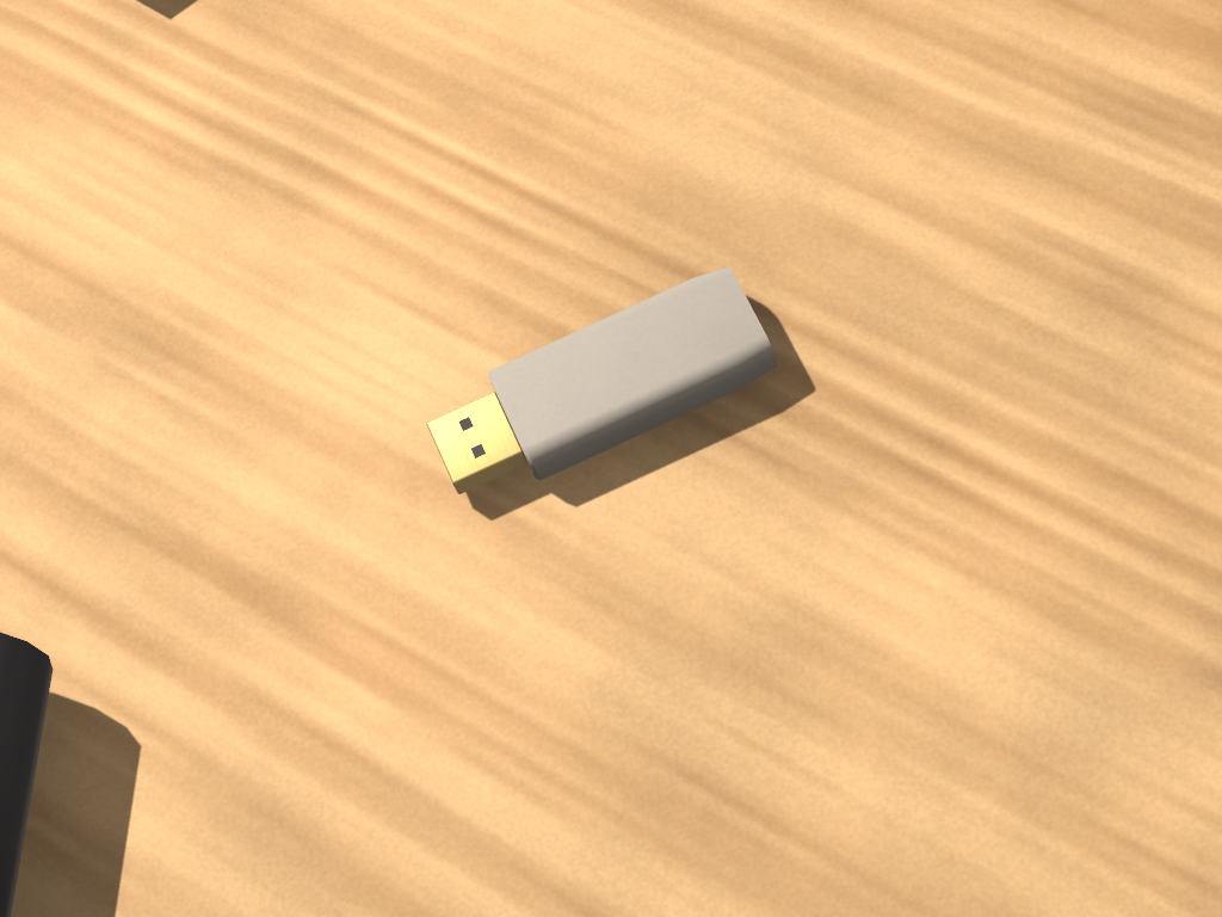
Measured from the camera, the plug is 40.3cm away.
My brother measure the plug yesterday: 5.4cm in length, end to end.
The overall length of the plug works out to 5.4cm.
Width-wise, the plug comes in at 1.9cm.
